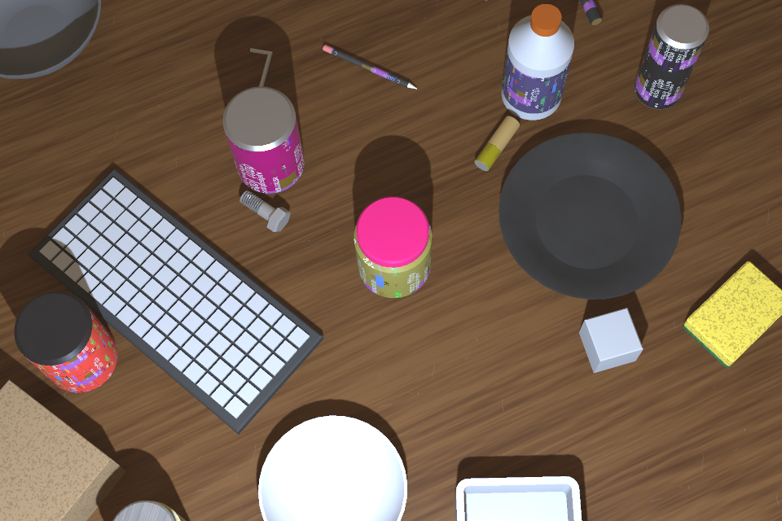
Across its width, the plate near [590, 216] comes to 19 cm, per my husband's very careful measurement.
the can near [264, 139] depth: 115.8 cm
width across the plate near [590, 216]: 19 cm
